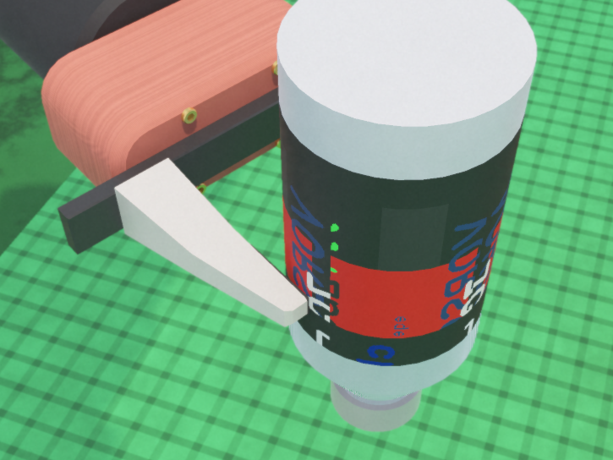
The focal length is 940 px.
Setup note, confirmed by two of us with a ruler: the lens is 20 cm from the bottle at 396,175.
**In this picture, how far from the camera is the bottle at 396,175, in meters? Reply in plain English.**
0.2 m.

